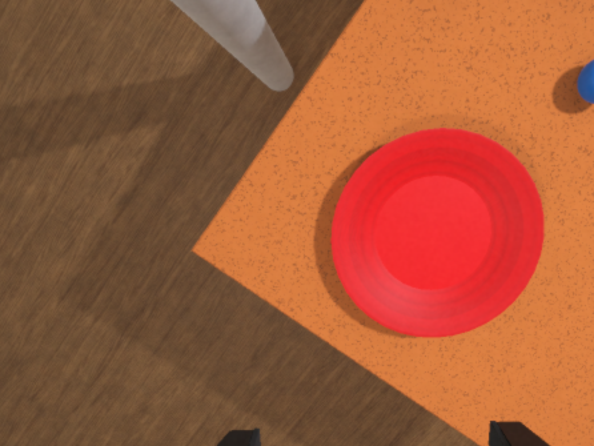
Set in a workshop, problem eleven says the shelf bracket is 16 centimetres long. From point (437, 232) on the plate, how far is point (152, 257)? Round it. 120 centimetres
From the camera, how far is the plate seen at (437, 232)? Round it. 41 centimetres
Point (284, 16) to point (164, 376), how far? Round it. 123 centimetres
